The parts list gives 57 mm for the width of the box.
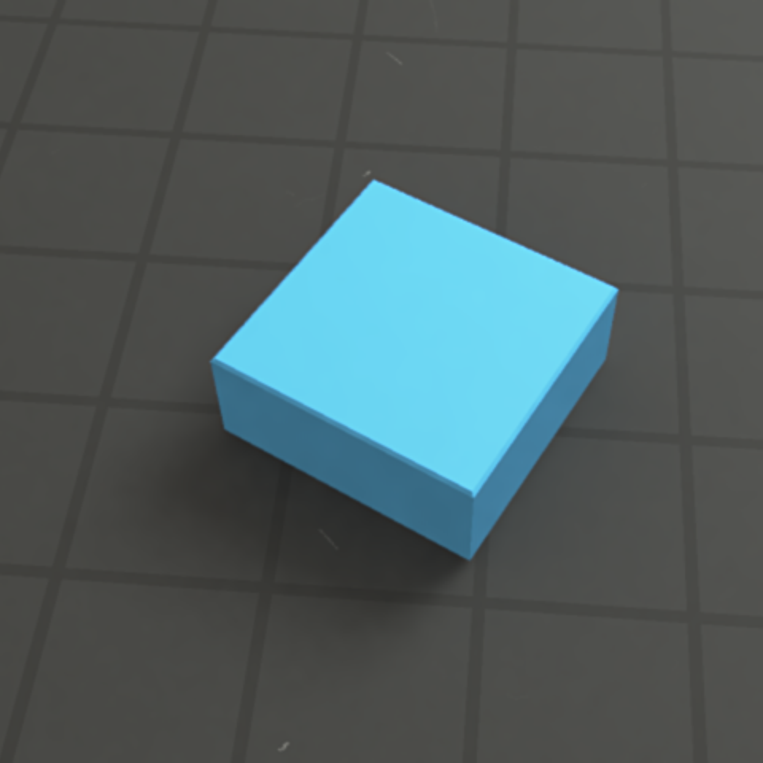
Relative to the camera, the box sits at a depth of 232 mm.
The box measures 57 mm across.
